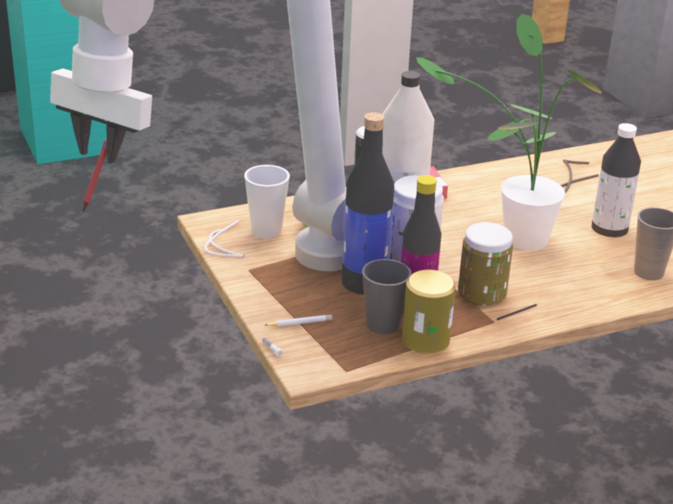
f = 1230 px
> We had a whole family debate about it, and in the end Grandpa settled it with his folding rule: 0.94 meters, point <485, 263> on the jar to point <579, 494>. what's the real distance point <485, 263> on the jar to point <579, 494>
0.94 meters
